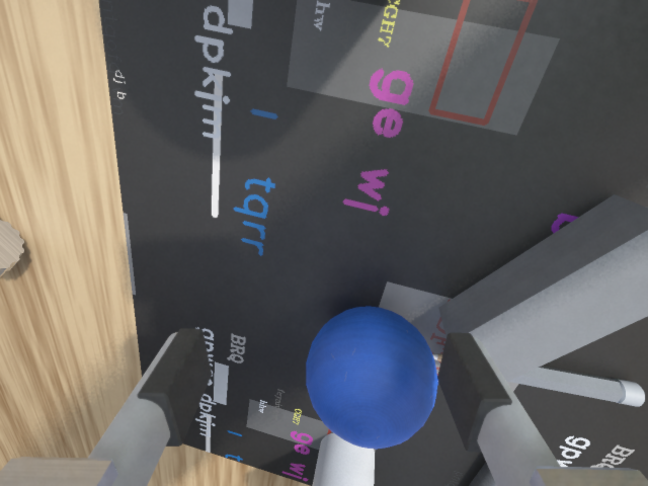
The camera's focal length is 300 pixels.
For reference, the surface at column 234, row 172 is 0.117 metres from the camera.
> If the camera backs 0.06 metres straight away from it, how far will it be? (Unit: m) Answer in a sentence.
Going by the figure you gave, it's 0.177 metres.
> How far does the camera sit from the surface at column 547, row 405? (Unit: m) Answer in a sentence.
That's 0.135 metres.
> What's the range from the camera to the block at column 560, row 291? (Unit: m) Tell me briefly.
0.09 metres.
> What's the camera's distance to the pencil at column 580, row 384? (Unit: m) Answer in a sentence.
The camera is 0.118 metres from the pencil at column 580, row 384.
